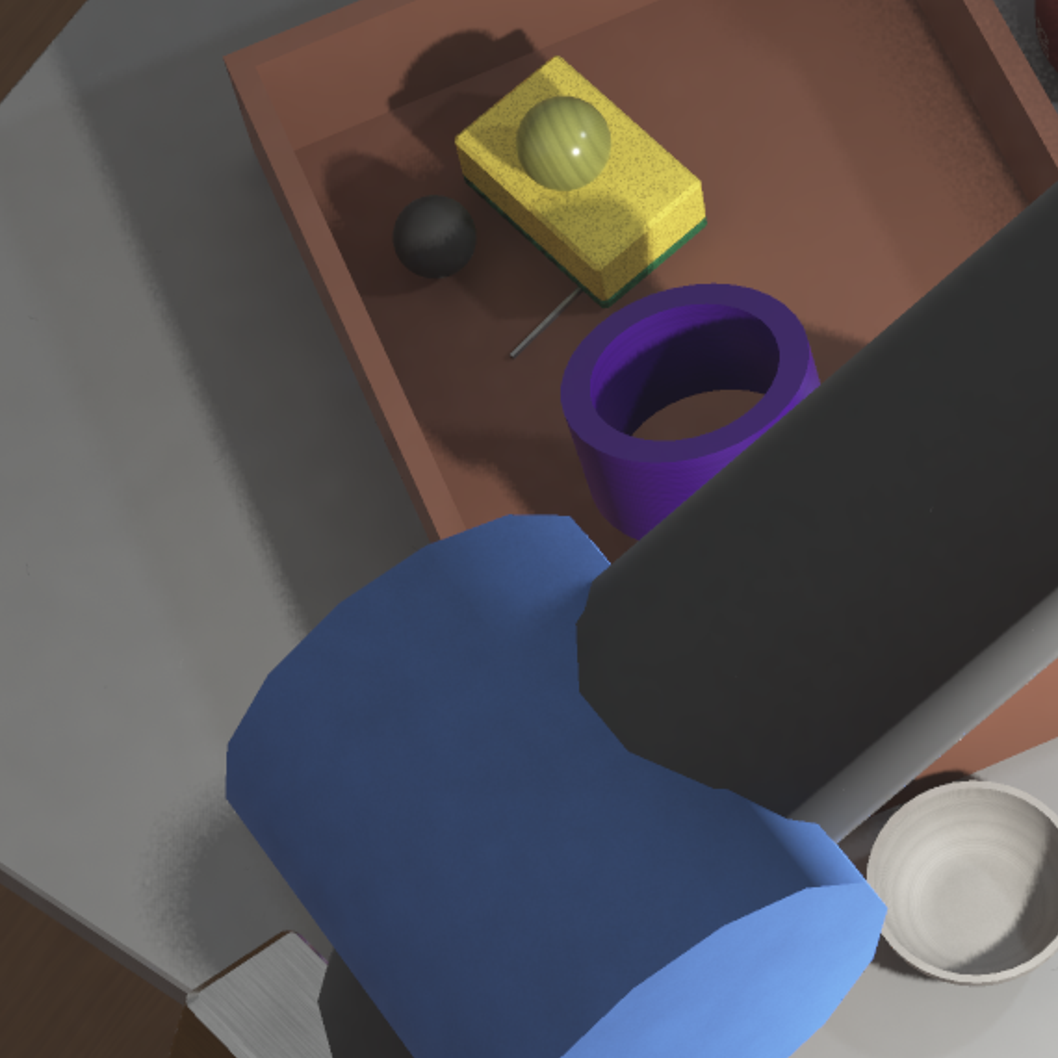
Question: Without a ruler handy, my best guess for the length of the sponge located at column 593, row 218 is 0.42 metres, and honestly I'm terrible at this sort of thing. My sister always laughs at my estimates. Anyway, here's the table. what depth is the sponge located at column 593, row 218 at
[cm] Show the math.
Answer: Actual size: about 9.8 cm
Endpoints: (497, 103), (665, 258)
Size in pixels = sqrt((665 - 497)^2 + (258 - 103)^2) = 229 px
Focal length: about 4380 px
Distance = focal length * actual size / size in pixels = 4380 * 9.8 / 229 = 187.4 cm
